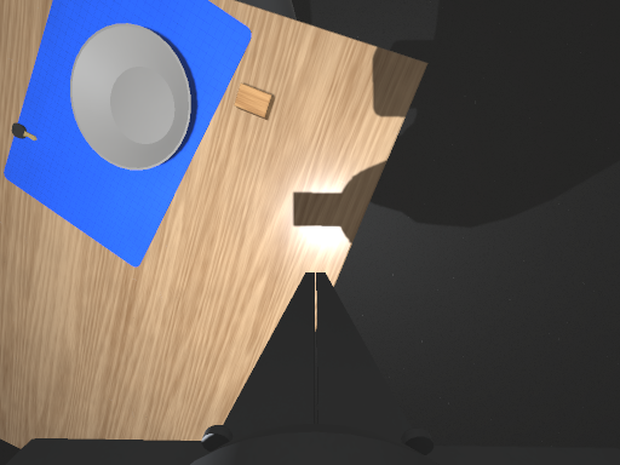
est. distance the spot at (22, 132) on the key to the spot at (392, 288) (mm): 1149
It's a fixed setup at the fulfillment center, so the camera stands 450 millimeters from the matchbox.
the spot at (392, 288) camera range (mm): 1037
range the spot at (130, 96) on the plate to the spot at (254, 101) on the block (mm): 187
